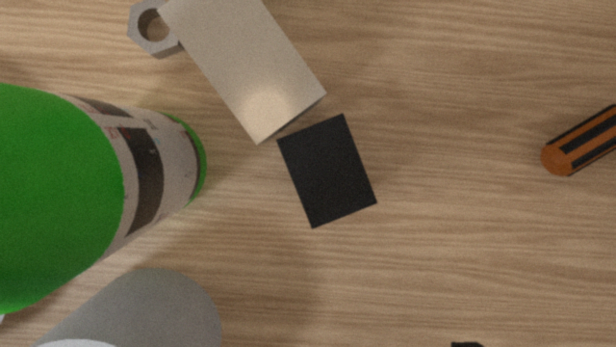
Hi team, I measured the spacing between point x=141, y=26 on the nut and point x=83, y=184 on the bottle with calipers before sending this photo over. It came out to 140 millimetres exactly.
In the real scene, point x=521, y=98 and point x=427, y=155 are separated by 61 millimetres, point to point.
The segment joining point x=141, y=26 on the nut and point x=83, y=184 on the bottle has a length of 140 millimetres.
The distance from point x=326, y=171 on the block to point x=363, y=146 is 50 millimetres.
